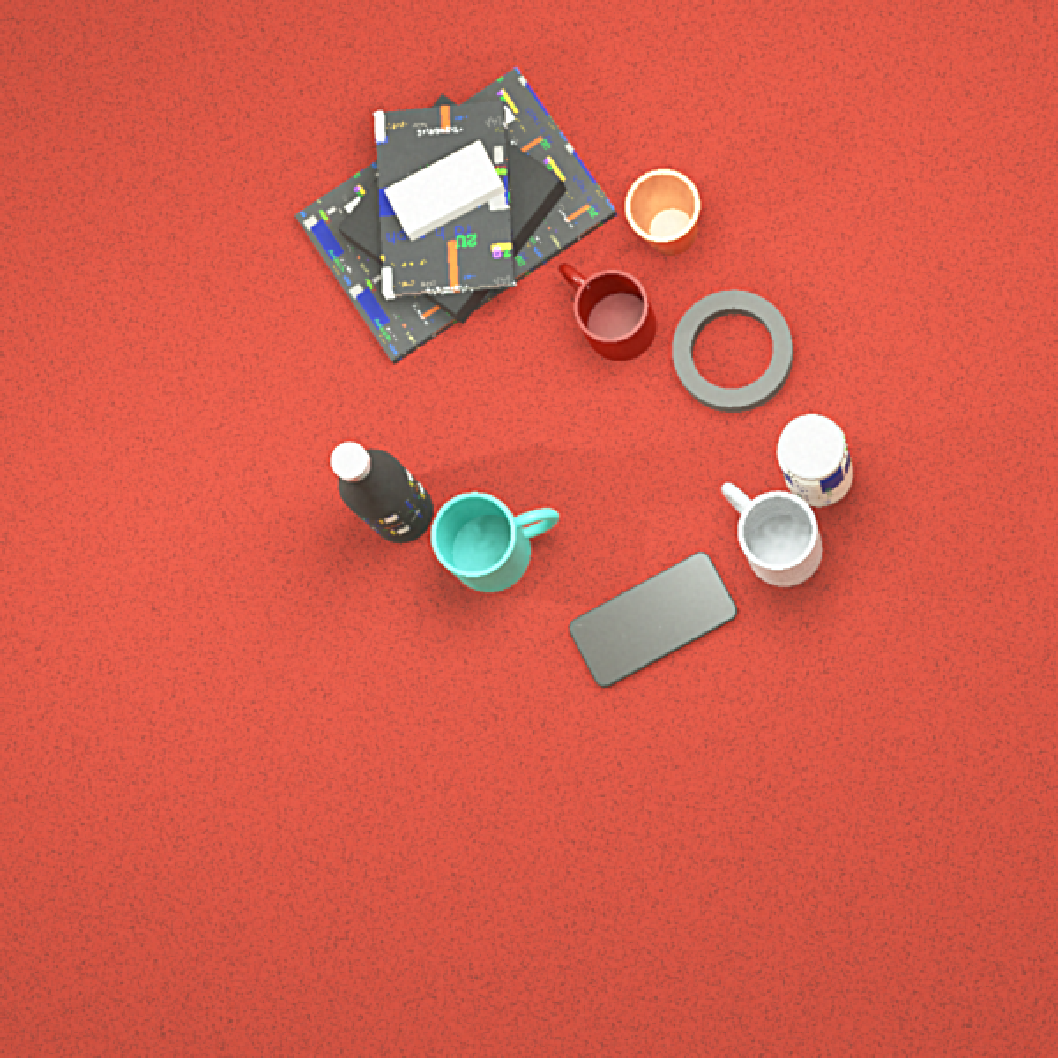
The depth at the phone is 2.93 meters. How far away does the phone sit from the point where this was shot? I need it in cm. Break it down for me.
Depth = 293.0 cm (as stated)
There's nothing to calculate: the depth is 293.0 cm.
